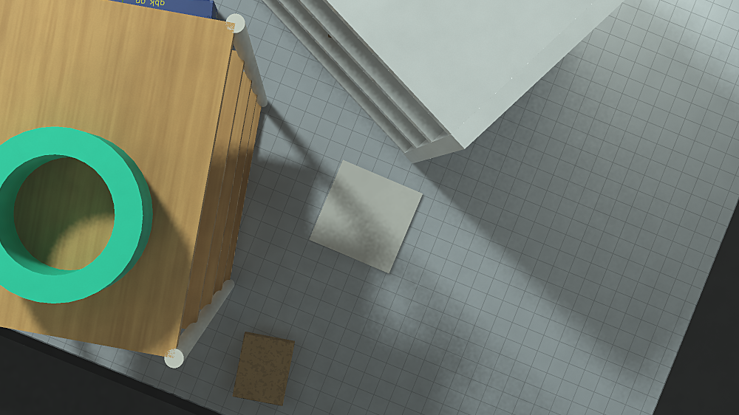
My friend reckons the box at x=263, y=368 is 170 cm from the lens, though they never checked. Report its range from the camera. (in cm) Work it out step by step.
Physical span ≈ 6.1 cm
Edges: (239, 364), (288, 373)
Apparent span = √((288 − 239)² + (373 − 364)²) = 50 px
Focal length ≈ 1090 px
Distance = focal length × physical span ÷ apparent span = 1090 × 6.1 ÷ 50 = 133.0 cm
